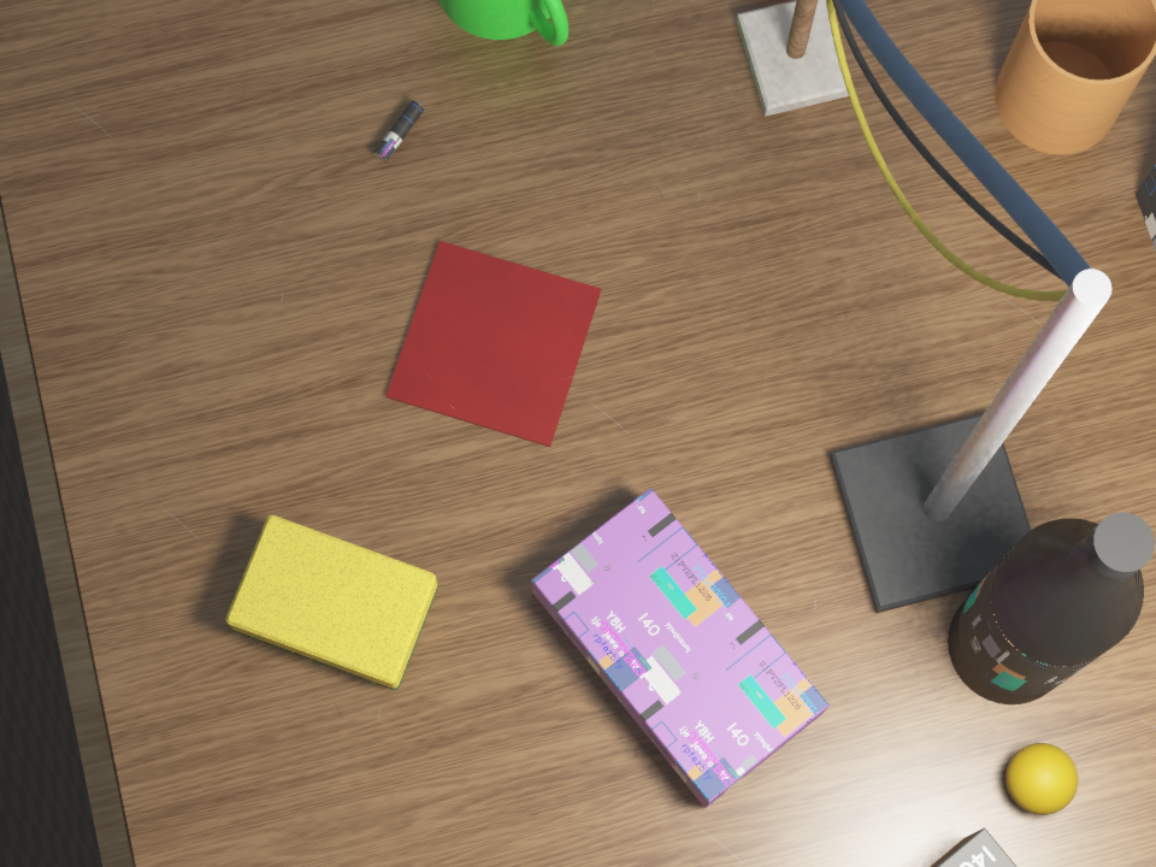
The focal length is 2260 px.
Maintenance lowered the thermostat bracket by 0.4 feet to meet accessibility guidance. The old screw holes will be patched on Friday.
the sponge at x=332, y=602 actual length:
0.4 feet
